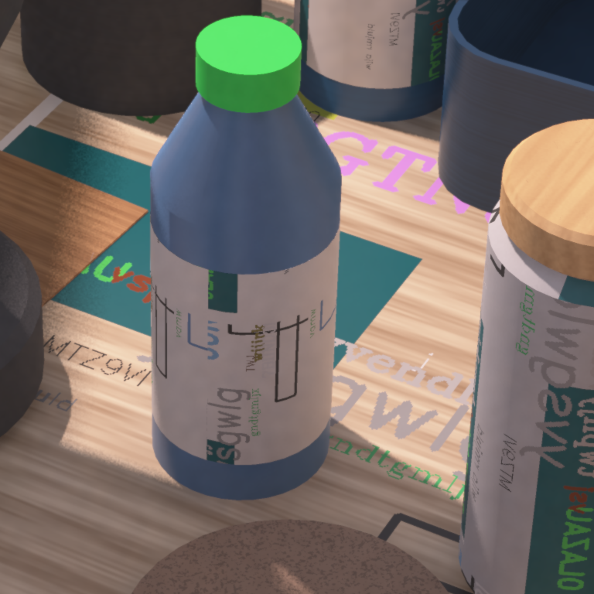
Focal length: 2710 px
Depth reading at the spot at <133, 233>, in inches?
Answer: About 37.3 inches.
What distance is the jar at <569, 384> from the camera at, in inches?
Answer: Close to 28.9 inches.
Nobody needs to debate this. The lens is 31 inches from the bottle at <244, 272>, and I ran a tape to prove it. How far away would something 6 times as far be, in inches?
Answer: That comes to 186 inches.
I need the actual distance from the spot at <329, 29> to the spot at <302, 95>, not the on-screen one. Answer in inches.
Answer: Straight line: 1.5 inches.
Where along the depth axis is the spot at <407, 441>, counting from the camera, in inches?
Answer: 34.2 inches.
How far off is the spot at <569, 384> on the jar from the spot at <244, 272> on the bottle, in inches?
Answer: Straight line: 4.2 inches.
